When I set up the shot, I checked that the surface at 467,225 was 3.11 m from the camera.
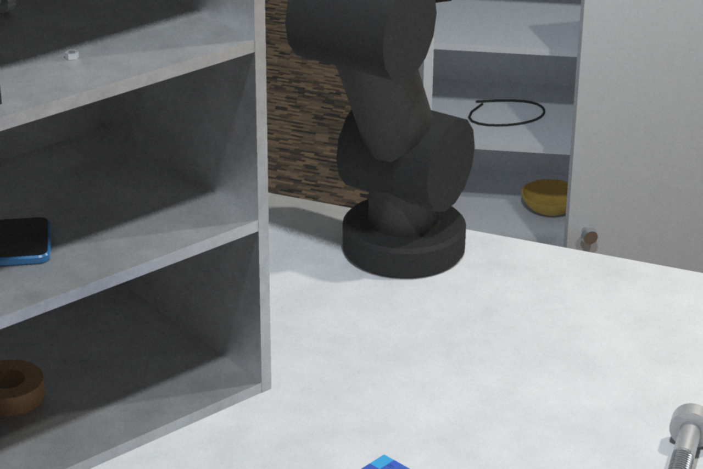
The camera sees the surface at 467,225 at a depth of 3.11 m.
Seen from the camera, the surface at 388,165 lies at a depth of 1.83 m.
